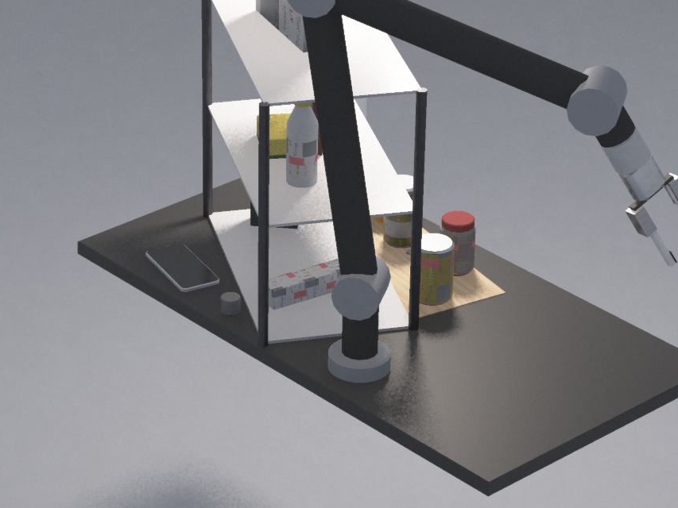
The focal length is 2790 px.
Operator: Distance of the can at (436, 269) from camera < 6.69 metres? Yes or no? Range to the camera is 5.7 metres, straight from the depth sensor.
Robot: yes
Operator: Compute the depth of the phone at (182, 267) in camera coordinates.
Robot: 5.85 metres
